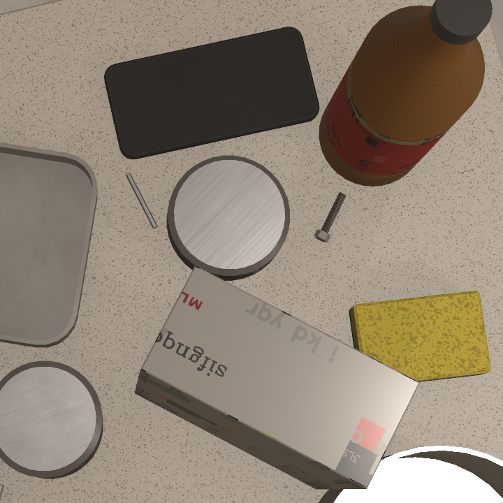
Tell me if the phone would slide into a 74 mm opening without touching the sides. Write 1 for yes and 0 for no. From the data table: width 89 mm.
0
